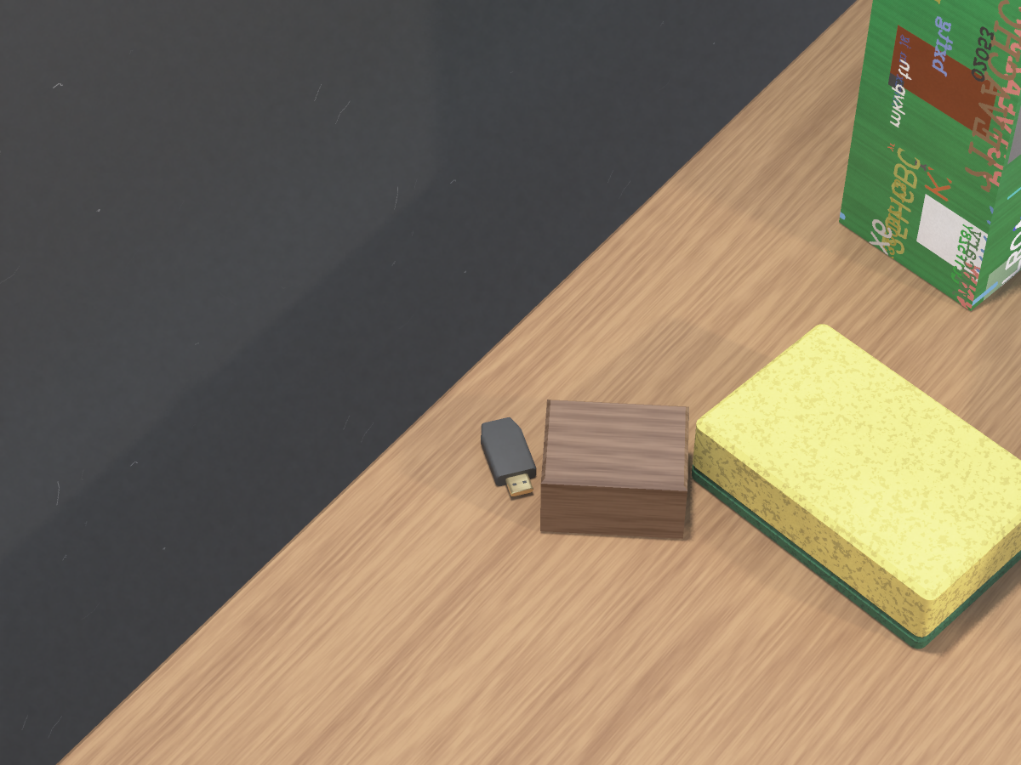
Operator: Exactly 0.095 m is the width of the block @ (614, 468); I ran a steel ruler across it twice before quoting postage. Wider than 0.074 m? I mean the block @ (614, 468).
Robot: Yes
